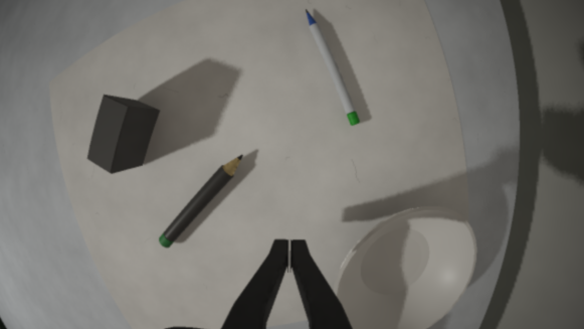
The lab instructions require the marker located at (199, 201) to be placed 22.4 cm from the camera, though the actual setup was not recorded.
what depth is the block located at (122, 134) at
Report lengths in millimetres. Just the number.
141

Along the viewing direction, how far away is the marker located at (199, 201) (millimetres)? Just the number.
179

